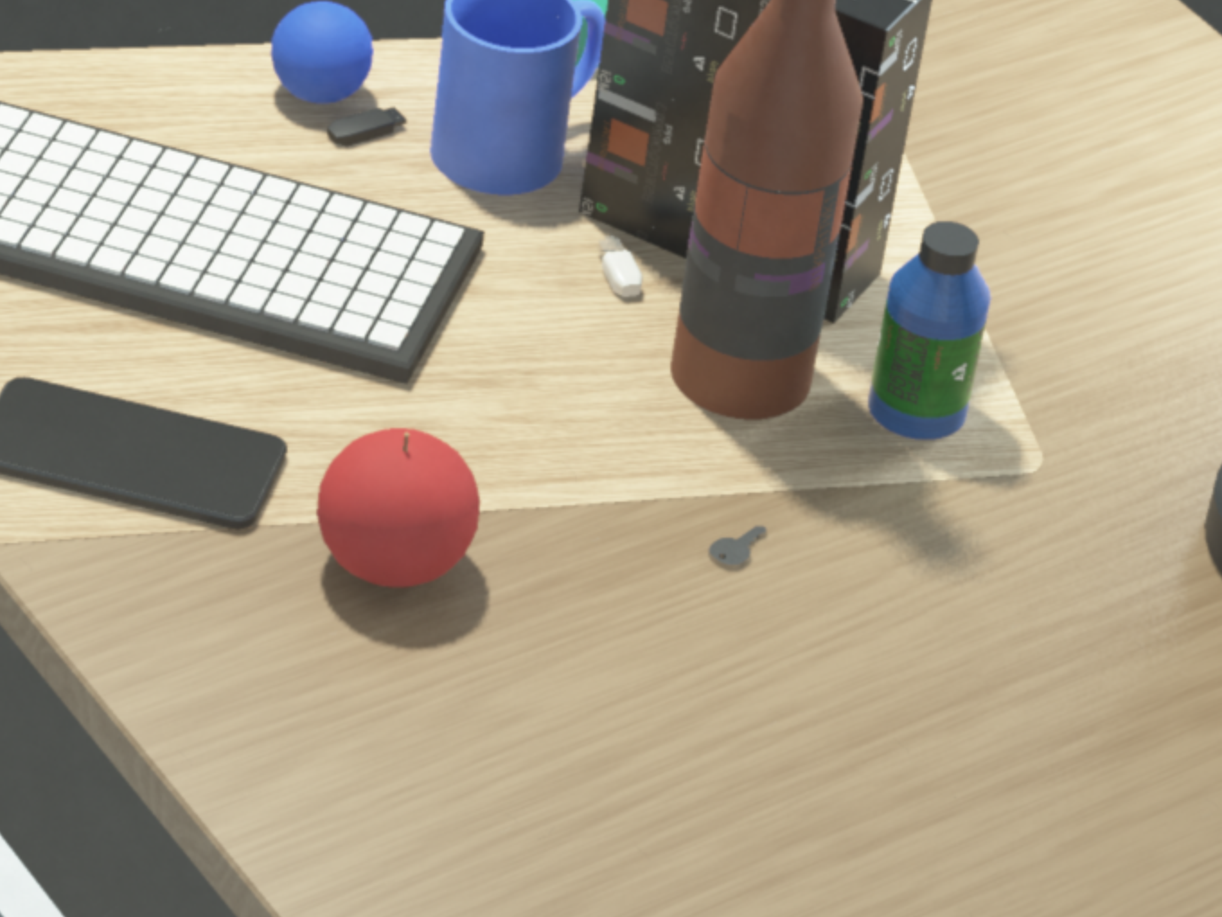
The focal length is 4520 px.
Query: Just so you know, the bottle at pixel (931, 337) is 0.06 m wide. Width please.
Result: 0.06 m
